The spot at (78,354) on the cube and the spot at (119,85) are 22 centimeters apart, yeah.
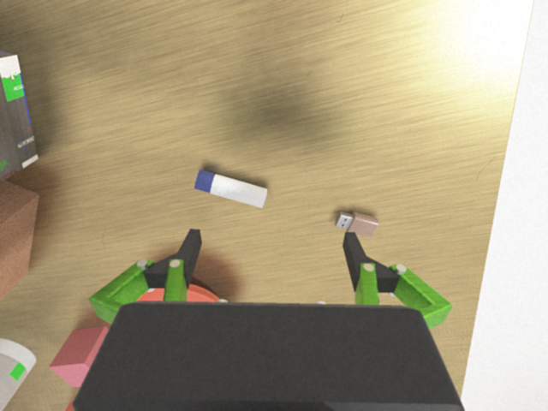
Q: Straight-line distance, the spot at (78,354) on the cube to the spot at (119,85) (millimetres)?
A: 220 mm
